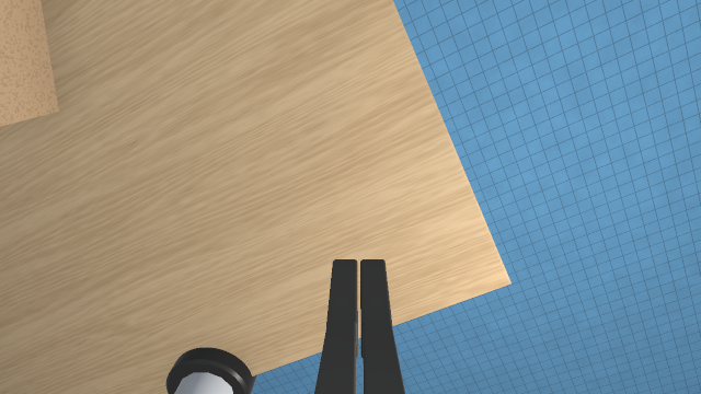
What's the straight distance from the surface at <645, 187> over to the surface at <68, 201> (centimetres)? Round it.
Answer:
119
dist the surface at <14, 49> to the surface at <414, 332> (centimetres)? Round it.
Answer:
115
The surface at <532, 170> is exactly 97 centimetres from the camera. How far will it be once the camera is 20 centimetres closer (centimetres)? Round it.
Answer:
77
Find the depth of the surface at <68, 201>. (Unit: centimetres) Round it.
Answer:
36
